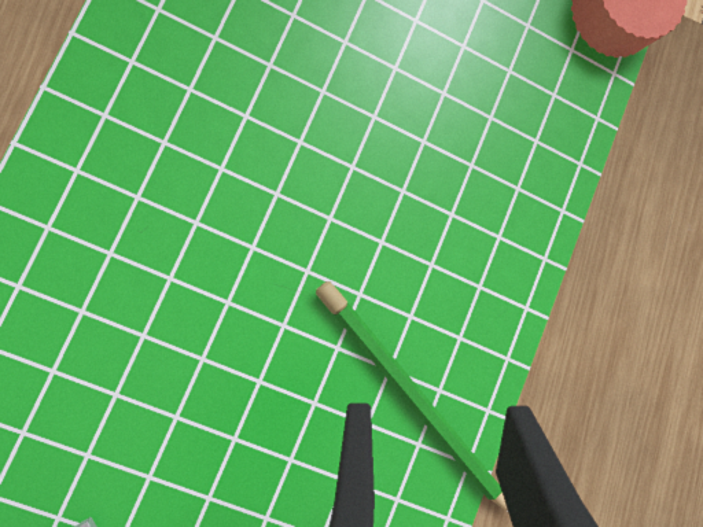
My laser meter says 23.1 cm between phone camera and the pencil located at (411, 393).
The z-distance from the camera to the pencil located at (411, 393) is 23.1 cm.
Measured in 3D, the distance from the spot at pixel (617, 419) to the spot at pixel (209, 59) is 25.8 cm.
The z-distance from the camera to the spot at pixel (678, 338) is 26.8 cm.
